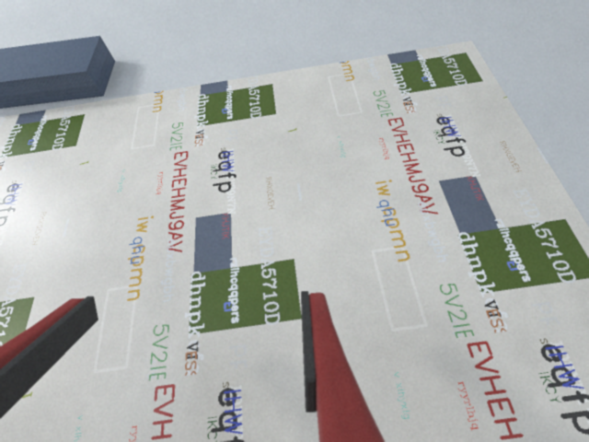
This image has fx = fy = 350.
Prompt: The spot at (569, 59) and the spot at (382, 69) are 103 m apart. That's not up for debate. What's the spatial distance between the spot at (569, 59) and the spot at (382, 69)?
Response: I think there's been a mix-up: it looks like 103 millimetres, not 103 m.

